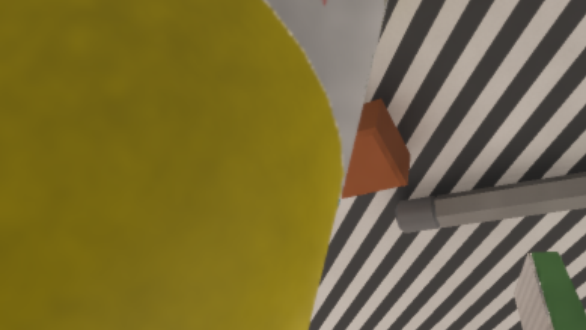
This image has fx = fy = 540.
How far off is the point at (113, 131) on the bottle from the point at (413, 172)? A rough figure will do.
about 5 inches

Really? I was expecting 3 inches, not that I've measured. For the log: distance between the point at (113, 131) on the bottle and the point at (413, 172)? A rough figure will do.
about 5 inches

